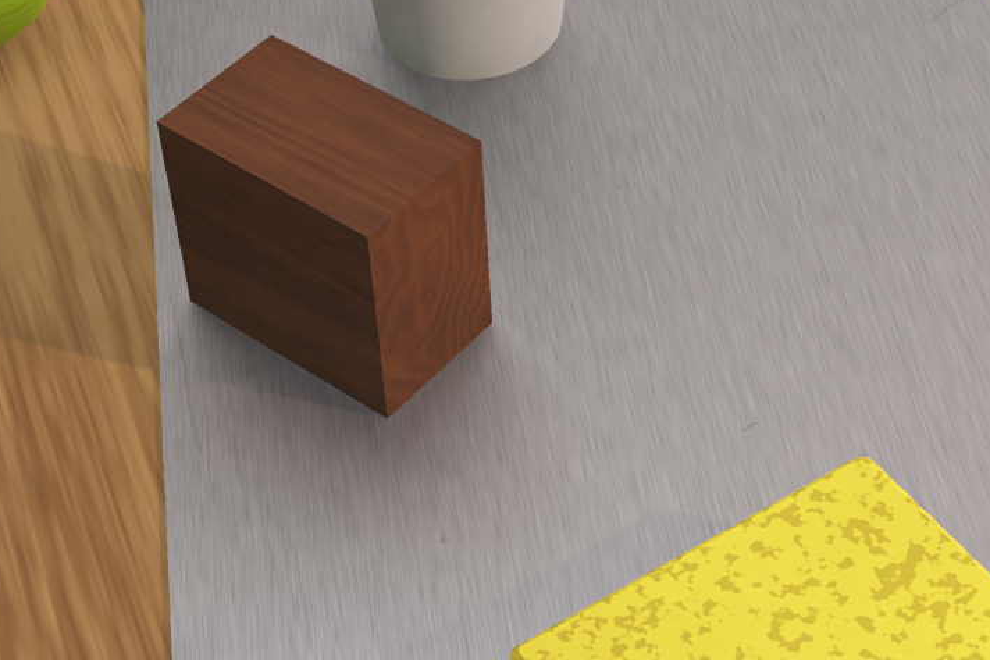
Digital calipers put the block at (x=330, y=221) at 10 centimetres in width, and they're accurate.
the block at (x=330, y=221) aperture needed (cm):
10
